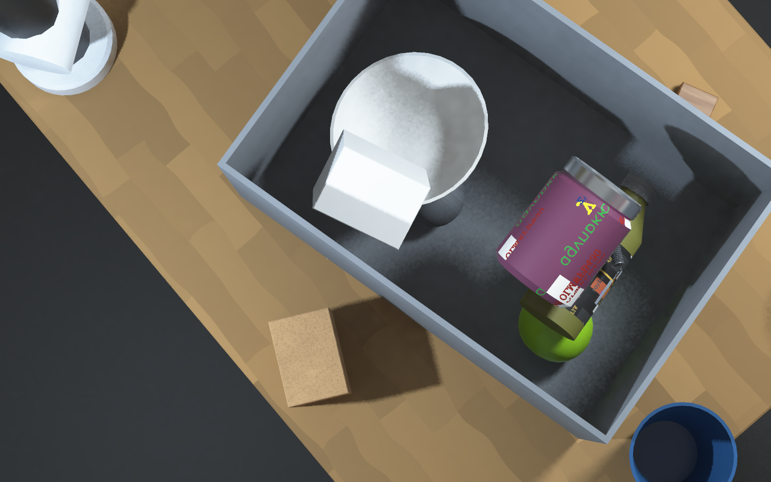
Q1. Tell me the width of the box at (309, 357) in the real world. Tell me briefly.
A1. Just about 0.06 metres.

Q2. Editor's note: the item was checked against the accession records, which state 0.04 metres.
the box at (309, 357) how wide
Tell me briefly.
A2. 0.04 metres wide.

